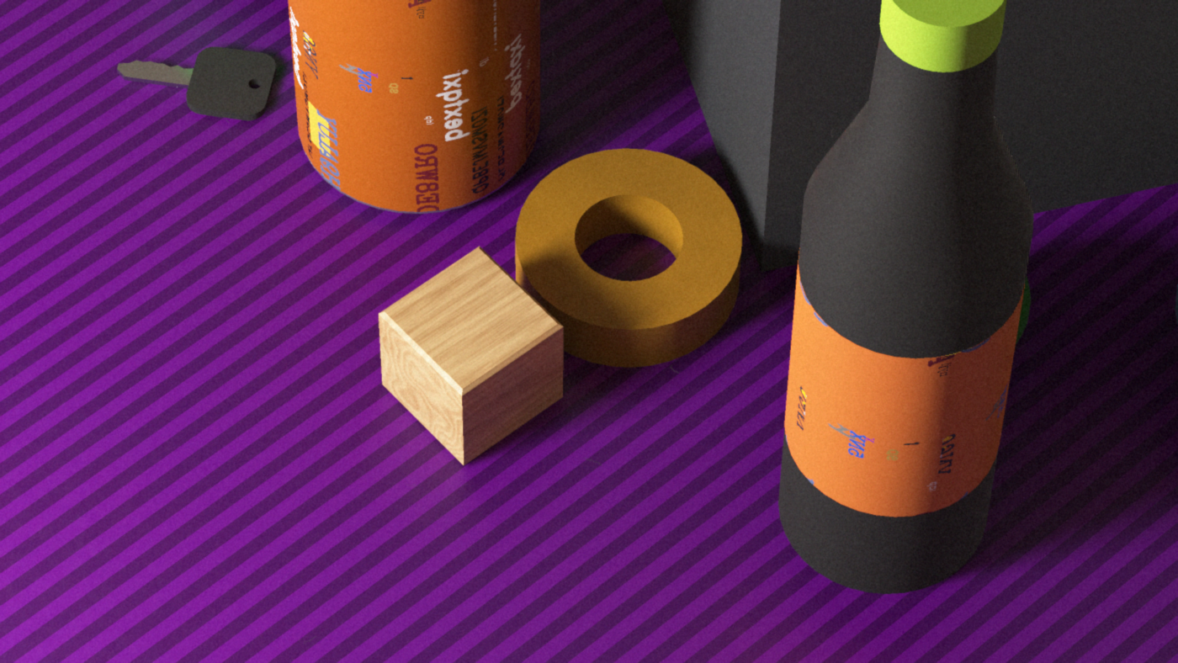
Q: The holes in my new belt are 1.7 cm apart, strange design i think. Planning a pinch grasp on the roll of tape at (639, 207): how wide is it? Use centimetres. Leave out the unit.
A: 7
